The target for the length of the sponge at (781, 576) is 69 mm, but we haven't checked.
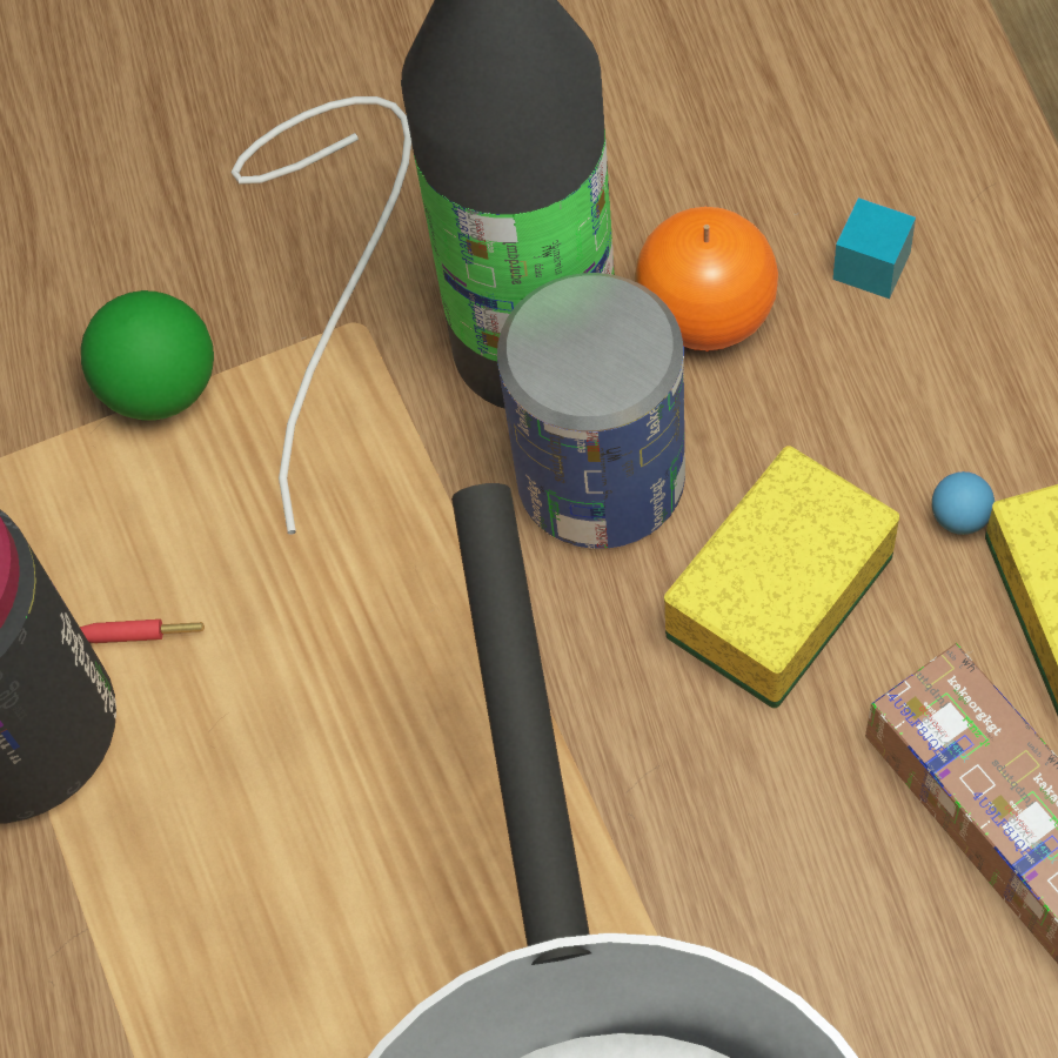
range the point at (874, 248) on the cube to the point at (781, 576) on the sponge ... 177 mm
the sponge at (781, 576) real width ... 65 mm
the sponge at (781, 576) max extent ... 96 mm
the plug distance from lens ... 903 mm
